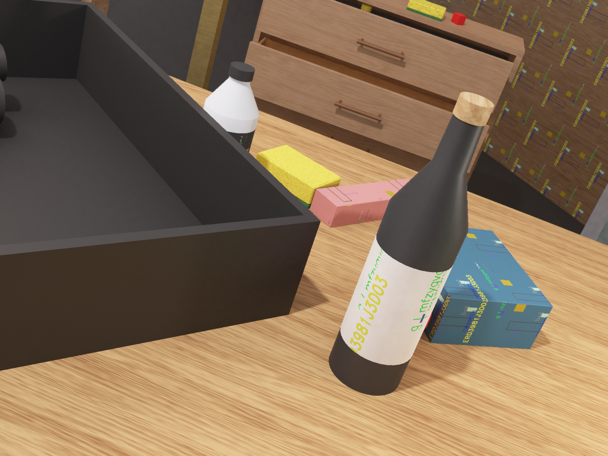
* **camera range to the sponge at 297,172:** 1072 mm
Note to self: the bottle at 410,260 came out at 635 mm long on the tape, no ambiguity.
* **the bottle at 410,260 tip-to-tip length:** 635 mm
